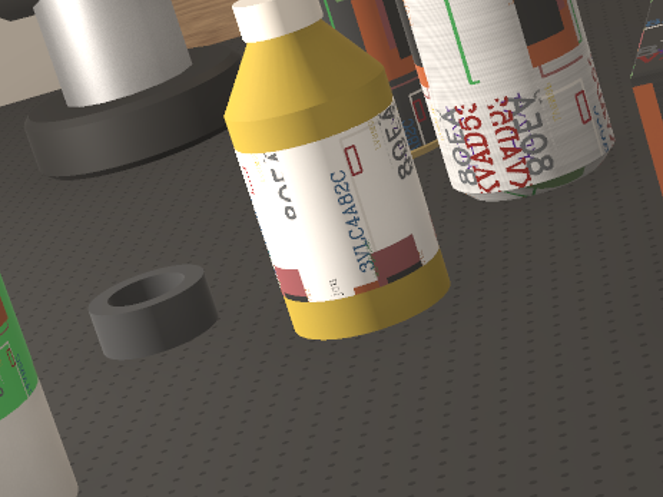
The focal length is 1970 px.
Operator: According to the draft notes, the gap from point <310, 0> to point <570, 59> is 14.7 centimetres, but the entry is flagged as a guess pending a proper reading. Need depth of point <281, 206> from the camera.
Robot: 69.6 centimetres.
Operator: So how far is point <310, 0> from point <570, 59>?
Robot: 14.2 centimetres.
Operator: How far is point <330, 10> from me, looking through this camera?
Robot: 88.5 centimetres.
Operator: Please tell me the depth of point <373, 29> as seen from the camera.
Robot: 88.9 centimetres.
